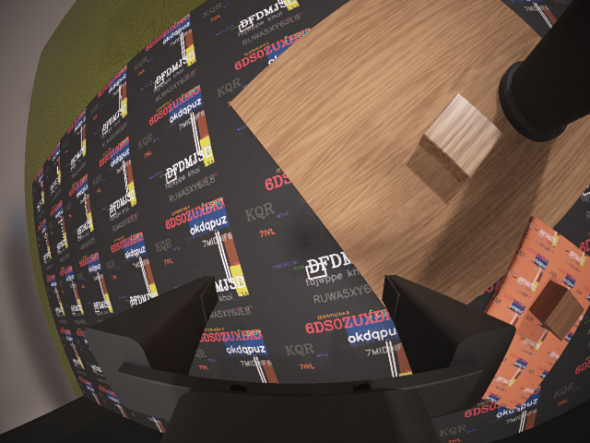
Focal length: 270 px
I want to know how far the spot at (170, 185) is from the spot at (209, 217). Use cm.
8.7

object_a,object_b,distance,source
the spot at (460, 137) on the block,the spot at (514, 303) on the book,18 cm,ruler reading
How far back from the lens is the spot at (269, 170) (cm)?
30.5

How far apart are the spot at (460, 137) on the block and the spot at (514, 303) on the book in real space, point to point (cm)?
18

